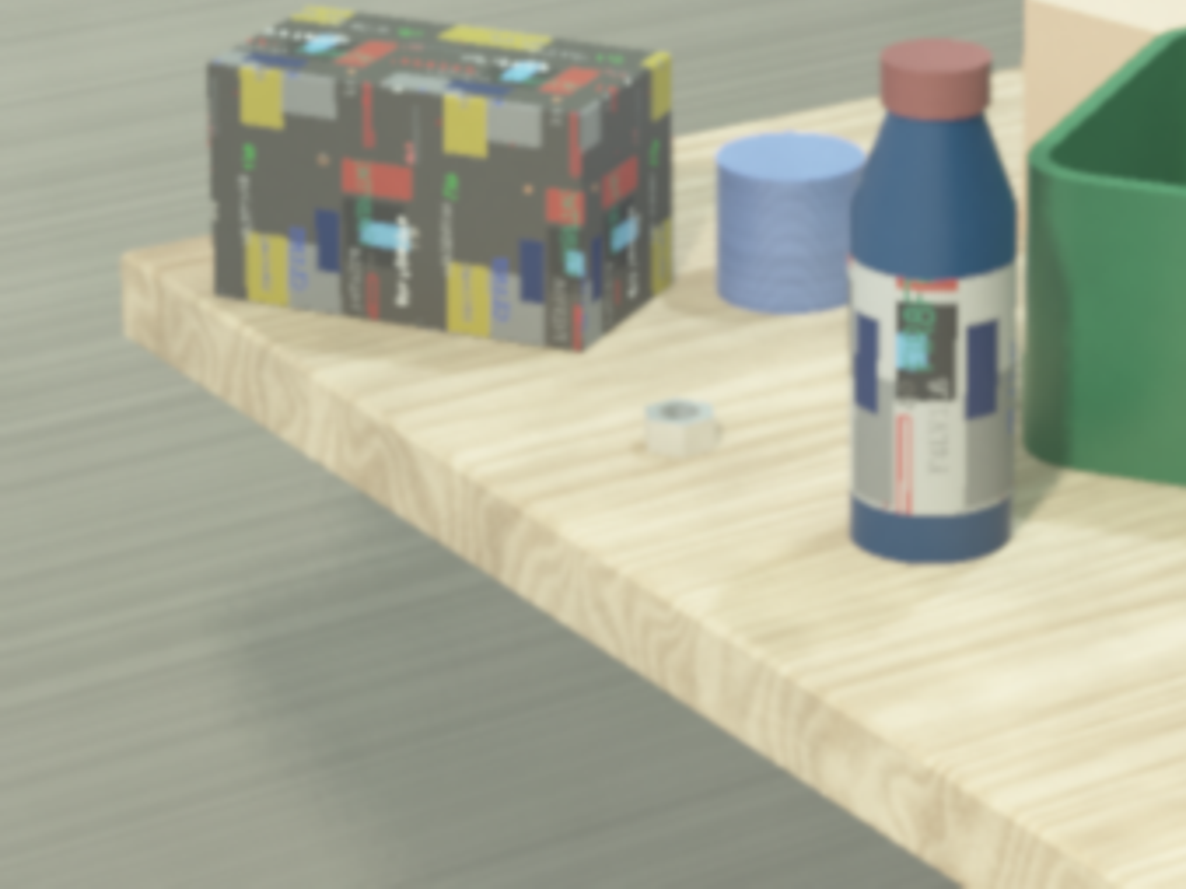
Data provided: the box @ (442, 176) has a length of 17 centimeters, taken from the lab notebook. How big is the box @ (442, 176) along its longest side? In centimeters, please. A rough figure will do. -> 17
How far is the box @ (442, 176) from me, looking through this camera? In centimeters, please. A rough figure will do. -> 177
